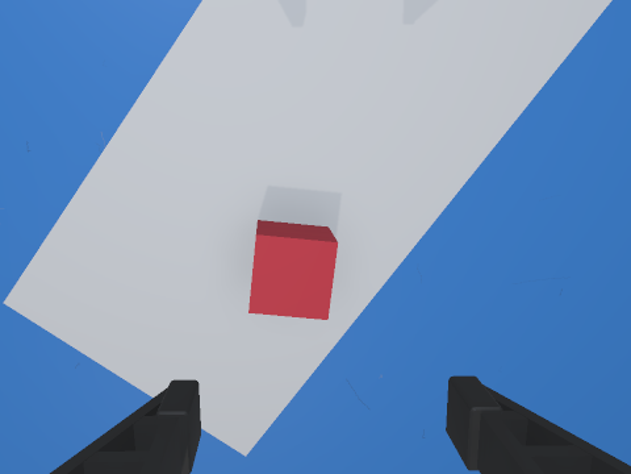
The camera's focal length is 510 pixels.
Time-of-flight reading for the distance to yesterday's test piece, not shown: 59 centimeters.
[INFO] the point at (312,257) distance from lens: 35 centimeters
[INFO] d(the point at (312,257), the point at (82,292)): 19 centimeters
